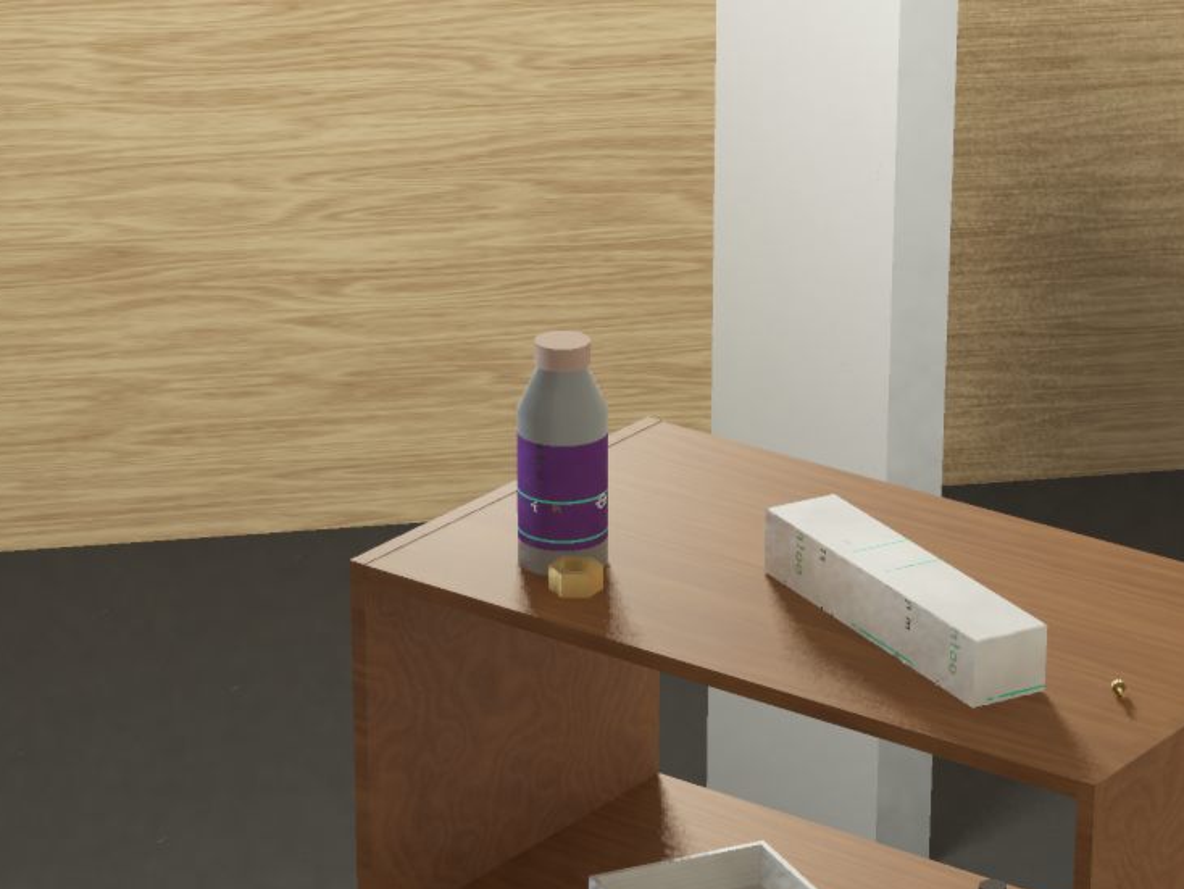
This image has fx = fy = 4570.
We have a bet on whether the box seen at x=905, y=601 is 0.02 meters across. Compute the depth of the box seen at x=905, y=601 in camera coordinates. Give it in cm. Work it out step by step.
True size ≈ 5.6 cm
Endpoints: (877, 644), (932, 556)
Size in pixels = √((932 - 877)² + (644 - 556)²) = 104 px
Depth = focal length · true size / size in pixels = 4570 · 5.6 / 104 = 246.1 cm
